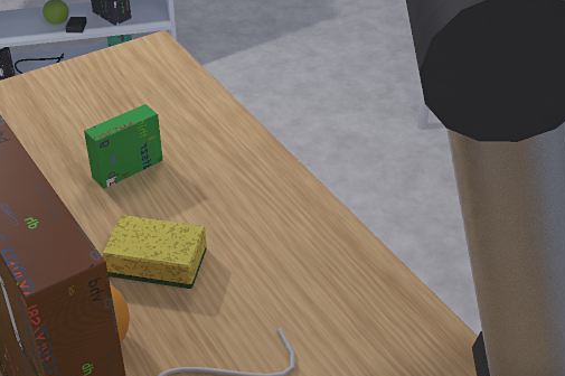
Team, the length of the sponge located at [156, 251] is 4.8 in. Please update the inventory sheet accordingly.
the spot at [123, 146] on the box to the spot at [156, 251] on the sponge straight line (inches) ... 7.9
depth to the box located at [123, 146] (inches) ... 47.5
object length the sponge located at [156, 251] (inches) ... 4.8
